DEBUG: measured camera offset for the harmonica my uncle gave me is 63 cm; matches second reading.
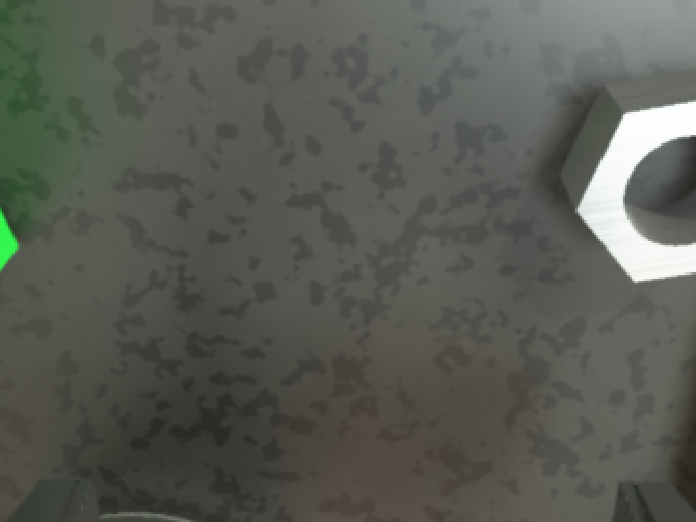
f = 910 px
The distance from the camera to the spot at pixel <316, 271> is 14.8 cm.
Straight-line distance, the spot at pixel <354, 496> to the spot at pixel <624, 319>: 5.9 cm.
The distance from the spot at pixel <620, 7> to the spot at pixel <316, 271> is 6 cm.
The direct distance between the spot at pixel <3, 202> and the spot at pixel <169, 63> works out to 3.6 cm.
